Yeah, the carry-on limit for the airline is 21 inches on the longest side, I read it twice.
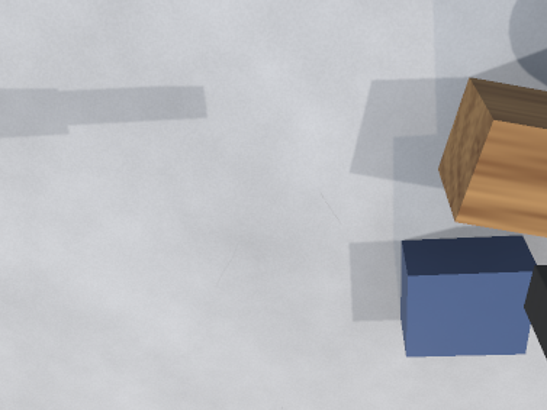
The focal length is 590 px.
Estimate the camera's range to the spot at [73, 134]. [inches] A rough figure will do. 7 inches
